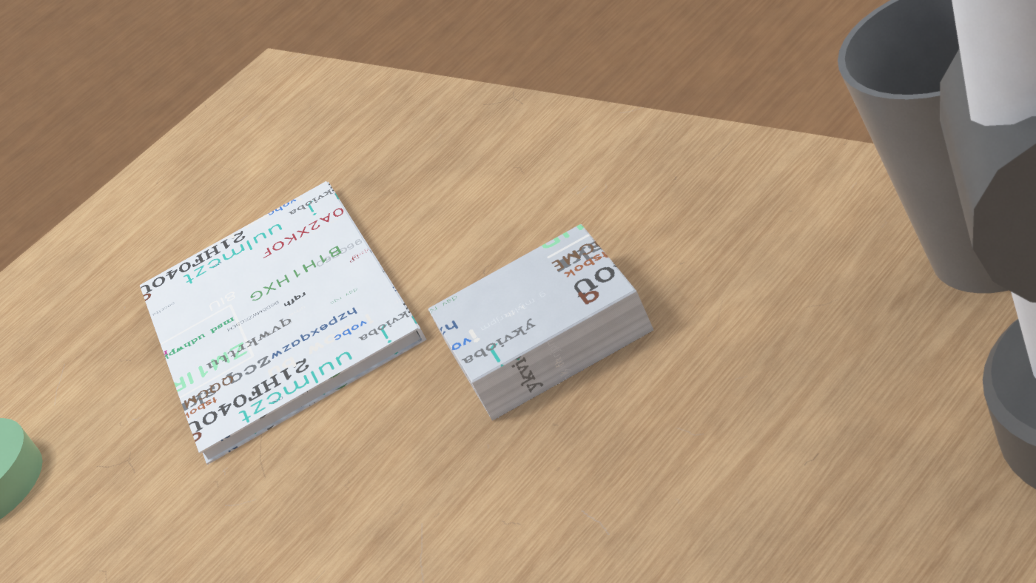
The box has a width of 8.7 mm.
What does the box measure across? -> It looks closer to 8.7 cm, so I'd double-check that 8.7 mm.
